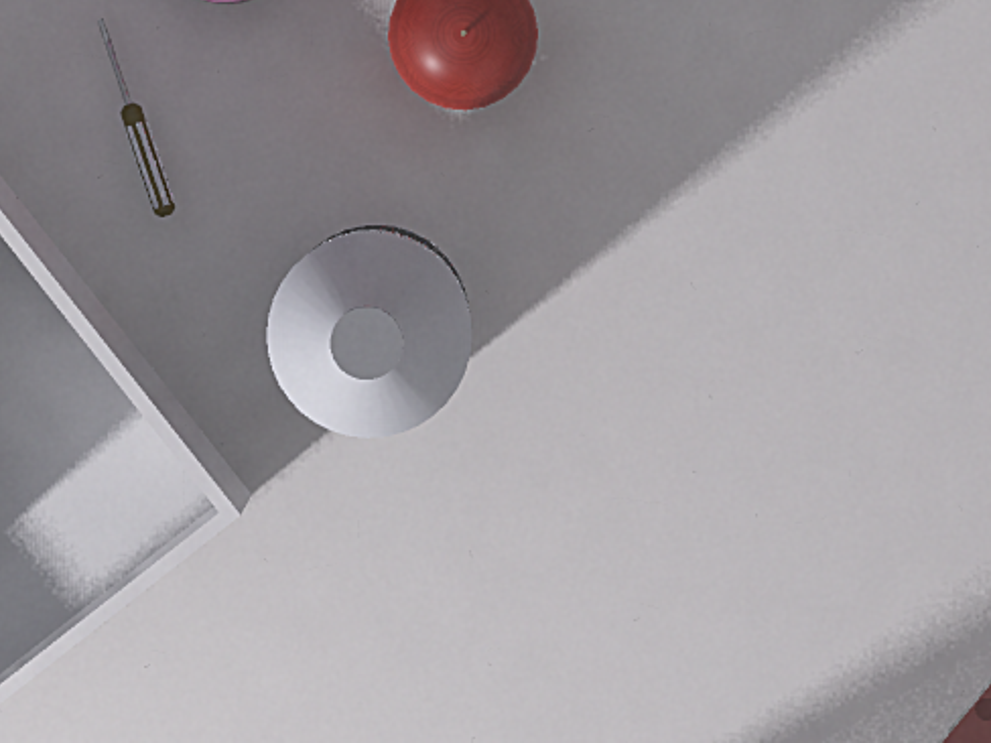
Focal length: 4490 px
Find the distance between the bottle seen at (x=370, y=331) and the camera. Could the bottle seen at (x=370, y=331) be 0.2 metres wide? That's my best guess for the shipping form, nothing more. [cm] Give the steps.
Actual size: about 8.8 cm
Endpoints: (277, 379), (462, 286)
Size in pixels = sqrt((462 - 277)^2 + (379 - 286)^2) = 207 px
Depth = focal length * actual size / size in pixels = 4490 * 8.8 / 207 = 190.9 cm
